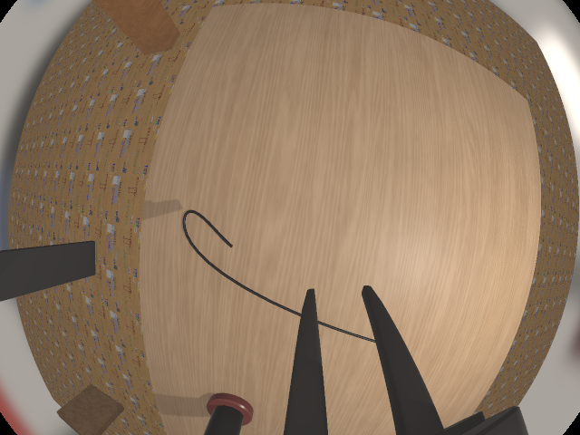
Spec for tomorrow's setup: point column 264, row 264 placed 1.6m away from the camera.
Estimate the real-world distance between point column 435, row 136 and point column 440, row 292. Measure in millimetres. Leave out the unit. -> 262
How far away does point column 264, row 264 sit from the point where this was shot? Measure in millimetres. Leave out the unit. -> 295
